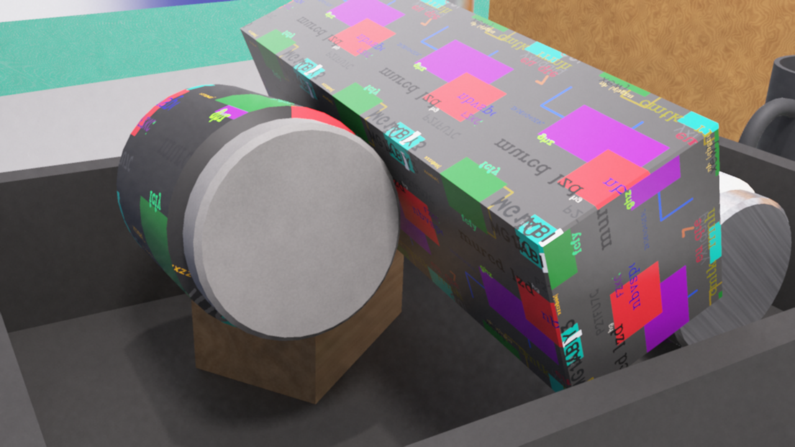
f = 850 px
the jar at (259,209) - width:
8cm.
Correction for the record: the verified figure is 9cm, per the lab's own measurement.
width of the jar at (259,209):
9cm.
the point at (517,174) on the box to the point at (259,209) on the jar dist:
10cm.
